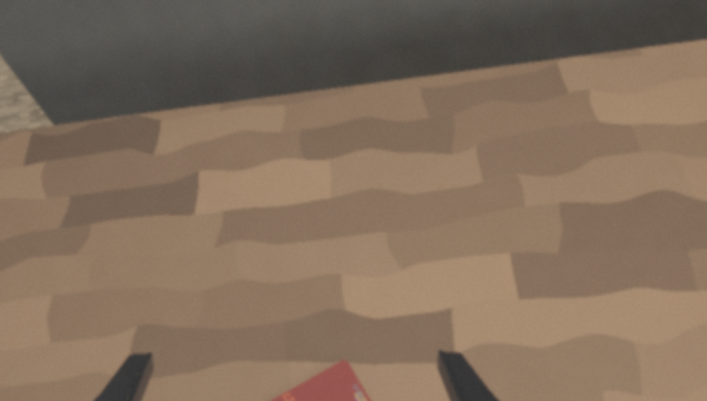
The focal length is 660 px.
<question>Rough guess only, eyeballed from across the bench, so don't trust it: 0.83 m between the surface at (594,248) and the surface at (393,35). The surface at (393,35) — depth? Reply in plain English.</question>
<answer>Roughly 0.785 m.</answer>
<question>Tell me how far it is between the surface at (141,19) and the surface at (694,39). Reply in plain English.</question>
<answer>They're about 0.637 m apart.</answer>
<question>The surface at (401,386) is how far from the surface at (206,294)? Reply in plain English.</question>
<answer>My estimate is 0.13 m.</answer>
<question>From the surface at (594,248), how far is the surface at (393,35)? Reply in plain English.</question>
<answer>It's about 0.462 m.</answer>
